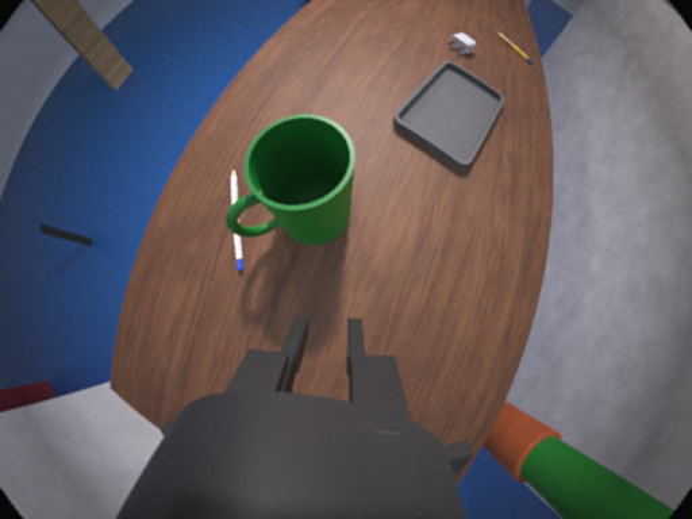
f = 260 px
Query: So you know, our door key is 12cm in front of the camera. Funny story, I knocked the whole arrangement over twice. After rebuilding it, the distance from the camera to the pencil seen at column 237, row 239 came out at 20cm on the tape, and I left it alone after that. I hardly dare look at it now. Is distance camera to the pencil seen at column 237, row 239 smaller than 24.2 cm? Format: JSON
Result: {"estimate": true}
